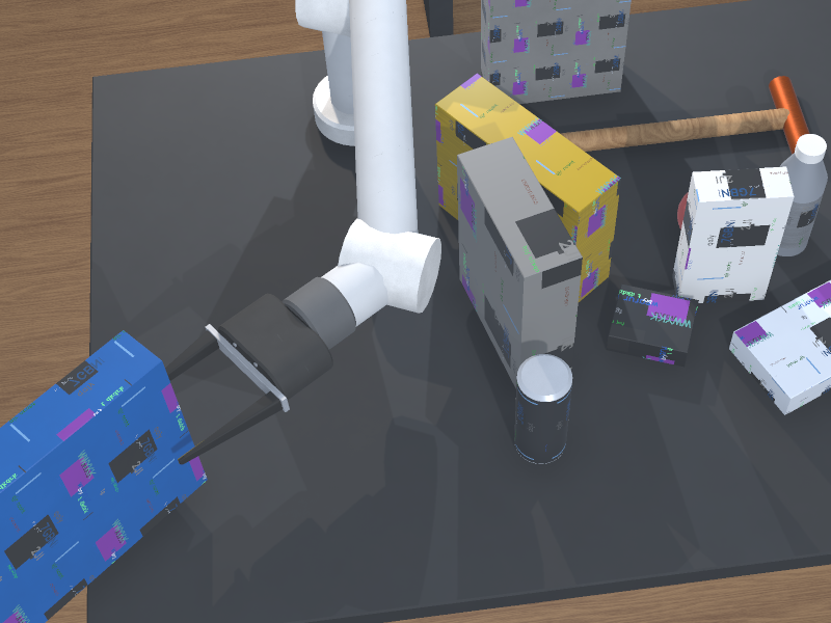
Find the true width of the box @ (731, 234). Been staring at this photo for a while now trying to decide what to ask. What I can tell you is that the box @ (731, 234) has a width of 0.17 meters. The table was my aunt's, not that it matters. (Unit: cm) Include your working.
Actual size: about 17.0 cm (your figure)
There's nothing to calculate: the width is 17.0 cm.
